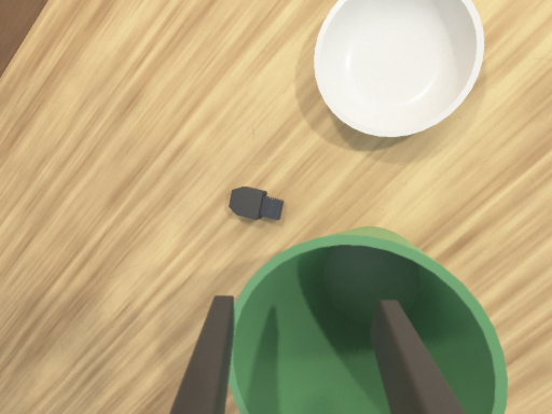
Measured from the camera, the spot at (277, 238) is 0.237 m away.
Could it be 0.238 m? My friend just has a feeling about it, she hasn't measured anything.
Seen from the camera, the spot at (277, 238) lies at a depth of 0.237 m.
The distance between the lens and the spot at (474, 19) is 0.179 m.
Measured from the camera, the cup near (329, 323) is 0.208 m away.
